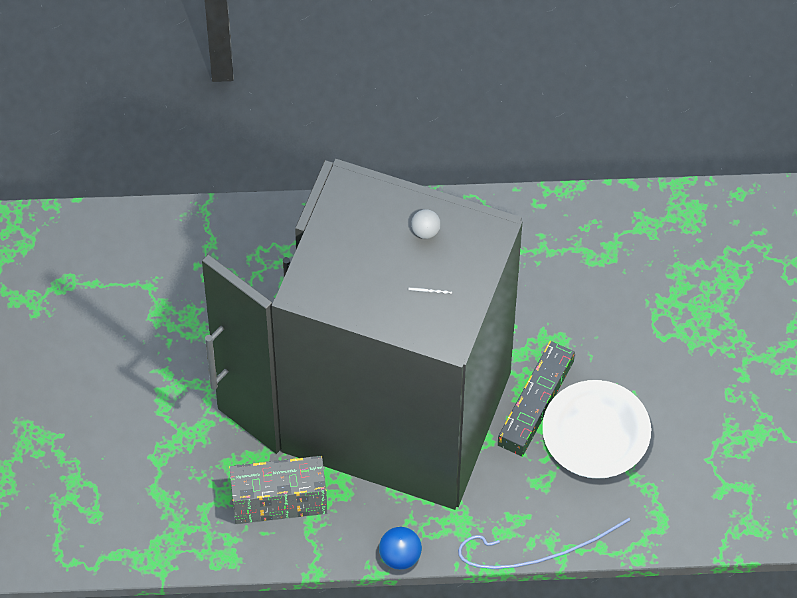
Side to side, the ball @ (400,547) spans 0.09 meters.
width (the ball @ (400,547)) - 0.09 meters
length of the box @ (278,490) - 0.2 meters
